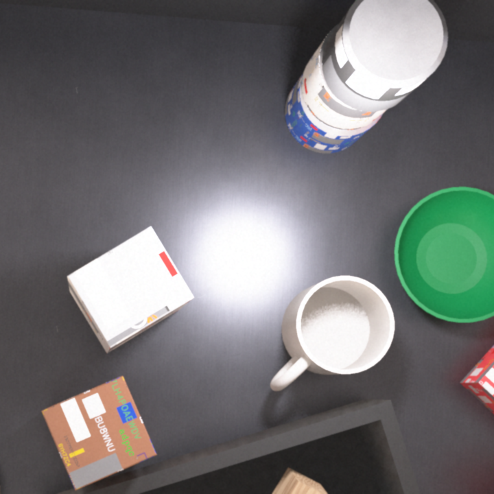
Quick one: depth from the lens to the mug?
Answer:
around 145.3 centimetres
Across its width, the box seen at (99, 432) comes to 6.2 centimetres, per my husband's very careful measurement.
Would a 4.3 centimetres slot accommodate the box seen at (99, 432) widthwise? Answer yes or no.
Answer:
no
